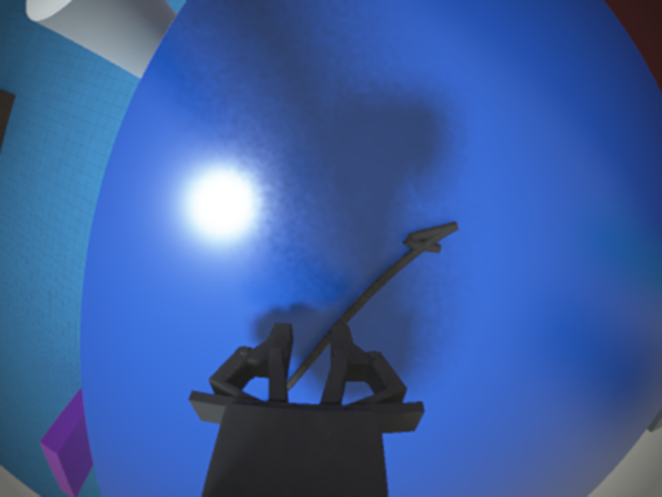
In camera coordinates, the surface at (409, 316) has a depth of 7 inches.
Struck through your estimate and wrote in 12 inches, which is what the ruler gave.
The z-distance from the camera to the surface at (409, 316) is 12 inches.
